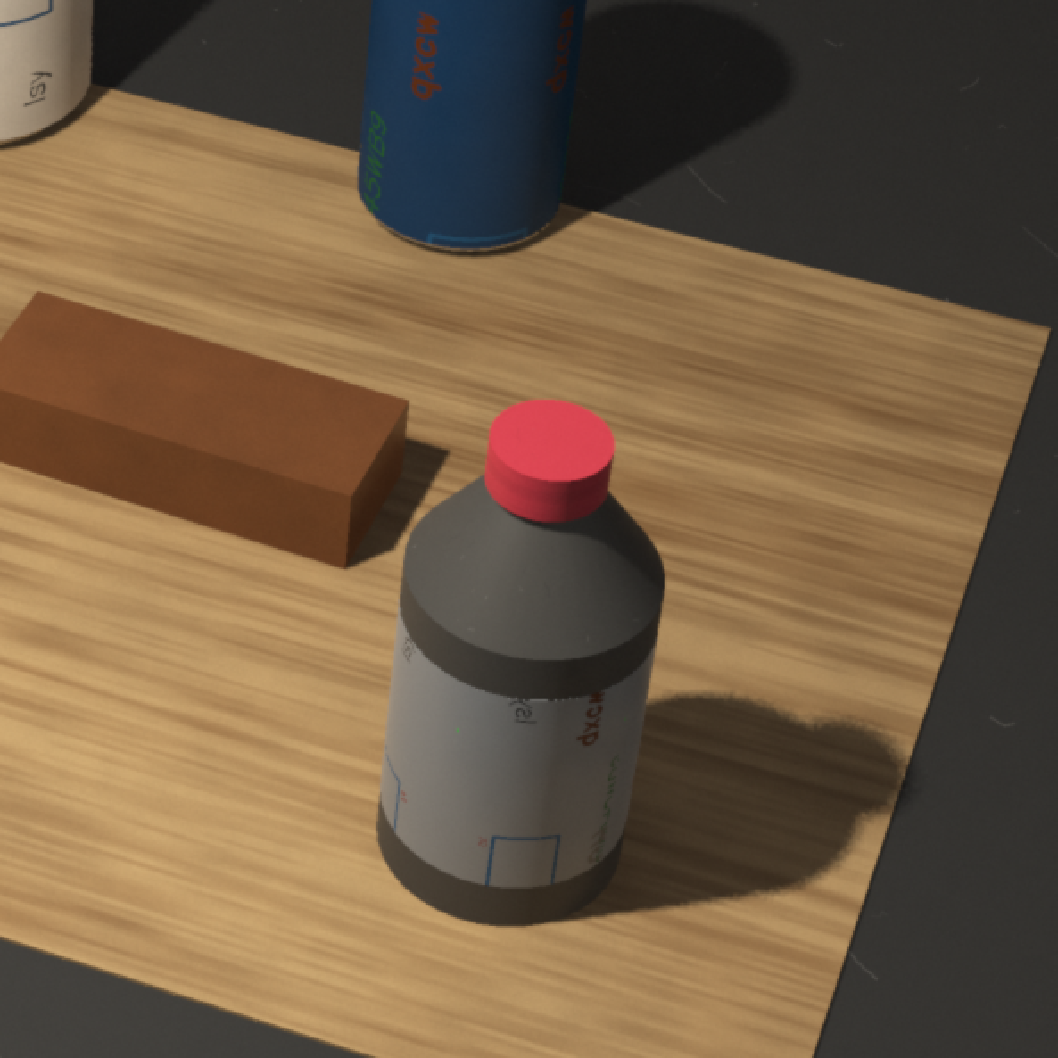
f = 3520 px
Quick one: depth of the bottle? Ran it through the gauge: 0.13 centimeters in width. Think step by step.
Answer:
0.13 centimeters can't be right, so I'll go by the picture.
Actual span ≈ 6.3 cm
Edge pixels: (395, 642), (647, 682)
Span in pixels = sqrt((647 - 395)^2 + (682 - 642)^2) = 255 px
Depth = focal length * actual span / span in pixels = 3520 * 6.3 / 255 = 87.0 cm
